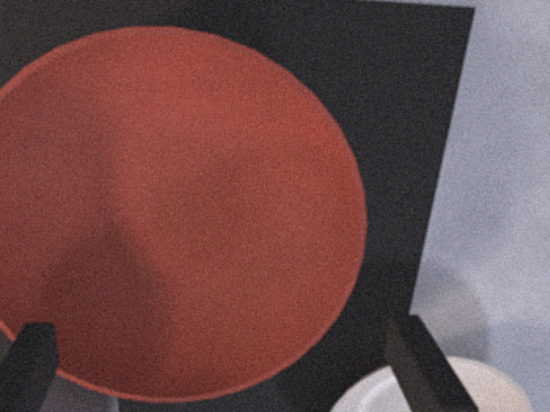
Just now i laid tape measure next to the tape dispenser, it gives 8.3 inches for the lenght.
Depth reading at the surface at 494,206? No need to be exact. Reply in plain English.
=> Its depth is about 11 inches.
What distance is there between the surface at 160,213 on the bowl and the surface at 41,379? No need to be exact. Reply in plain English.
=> approx 6 inches
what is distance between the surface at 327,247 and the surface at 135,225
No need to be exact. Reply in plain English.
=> I'd say 4 inches.
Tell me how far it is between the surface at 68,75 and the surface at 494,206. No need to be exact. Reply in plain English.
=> Around 9 inches.
